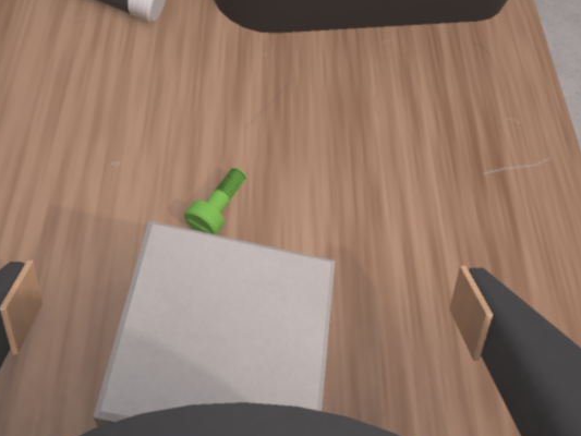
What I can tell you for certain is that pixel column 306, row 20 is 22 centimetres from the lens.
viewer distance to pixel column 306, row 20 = 22 centimetres
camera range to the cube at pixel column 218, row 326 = 11.6 centimetres
